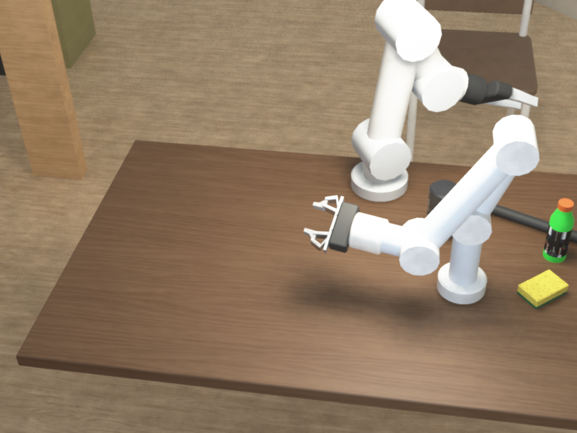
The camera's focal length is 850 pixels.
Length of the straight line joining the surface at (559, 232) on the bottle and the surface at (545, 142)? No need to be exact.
The surface at (559, 232) on the bottle and the surface at (545, 142) are 6 feet apart.
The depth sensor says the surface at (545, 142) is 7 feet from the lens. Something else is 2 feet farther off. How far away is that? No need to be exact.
That comes to 9 feet.
